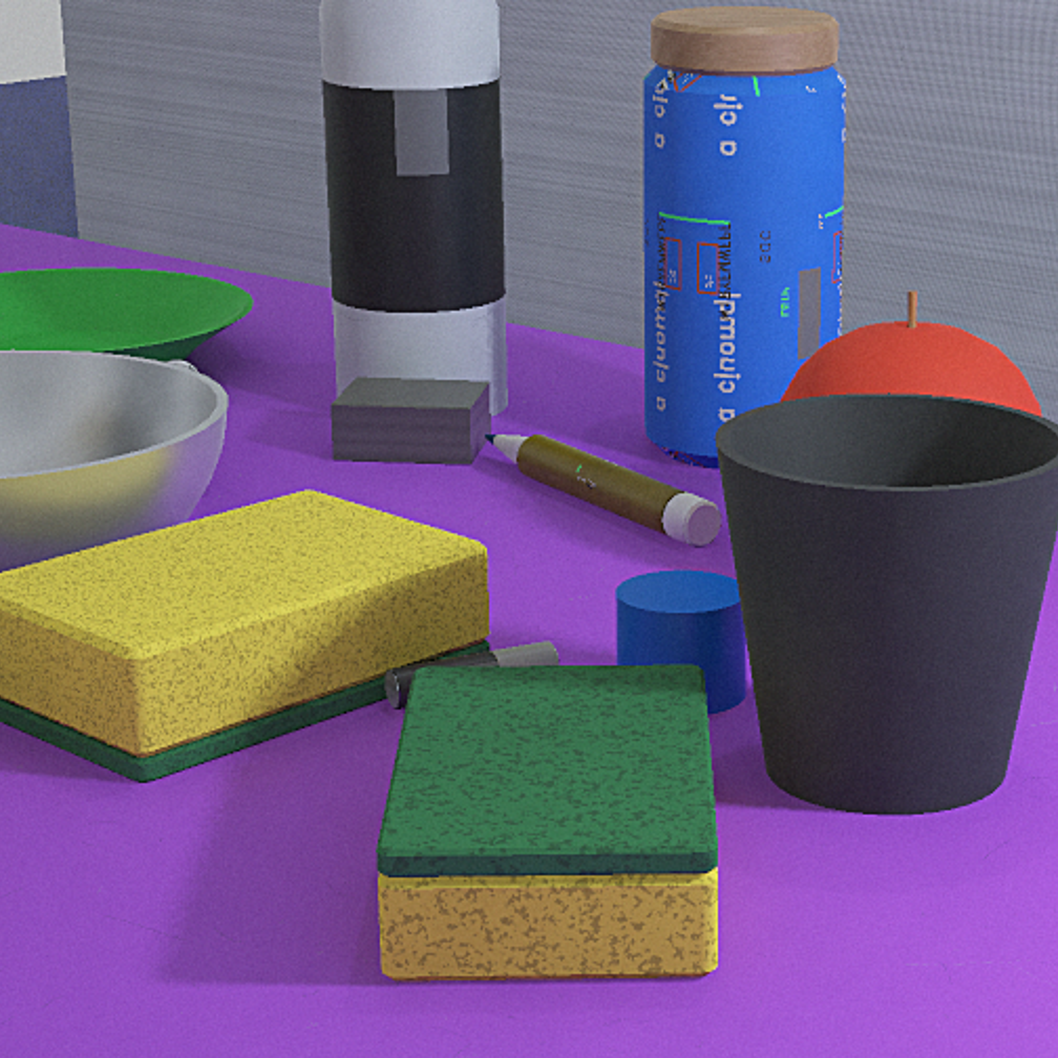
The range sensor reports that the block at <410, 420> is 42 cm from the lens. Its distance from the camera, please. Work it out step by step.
Distance from the camera ~ 42.0 cm (from the question)
No estimate is needed, so the answer is 42.0 cm.
